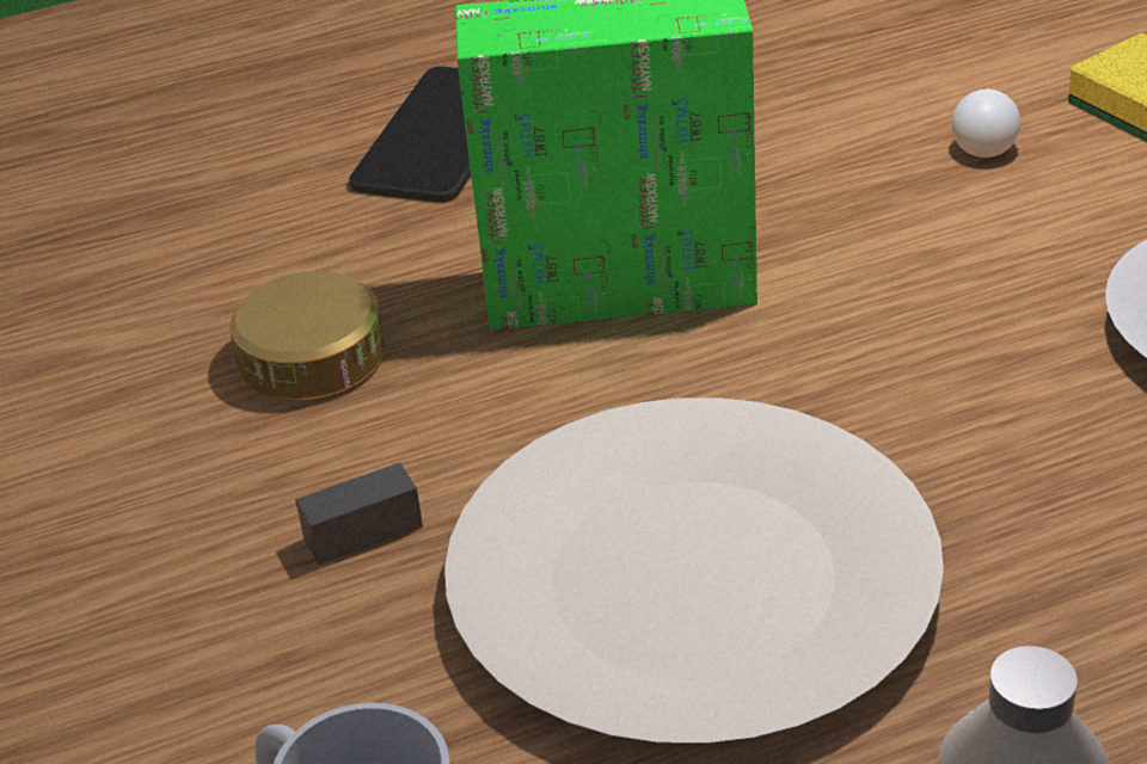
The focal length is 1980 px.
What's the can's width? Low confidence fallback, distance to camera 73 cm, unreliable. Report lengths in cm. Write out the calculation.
Depth ≈ 110.8 cm
Edges: (234, 348), (381, 323)
Size in the image = √((381 − 234)² + (348 − 323)²) = 149 px
Physical size = depth × size in the image / focal length = 110.8 × 149 / 1980 = 8.3 cm
